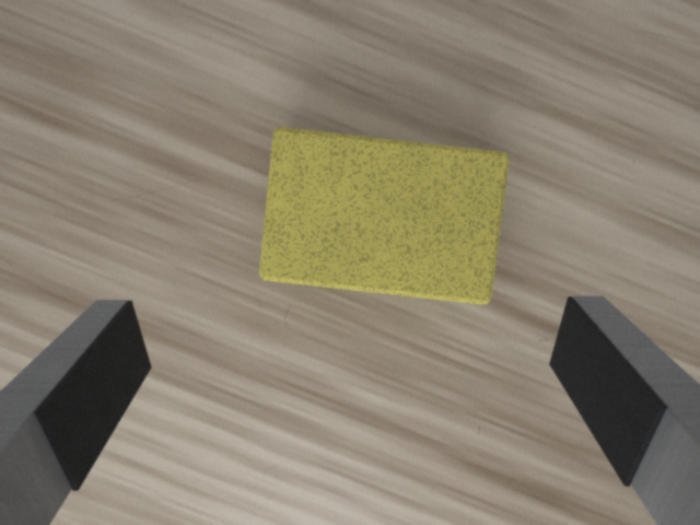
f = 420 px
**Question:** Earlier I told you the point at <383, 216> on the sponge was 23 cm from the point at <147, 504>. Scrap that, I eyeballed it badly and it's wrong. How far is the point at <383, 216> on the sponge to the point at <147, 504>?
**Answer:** About 17.5 cm

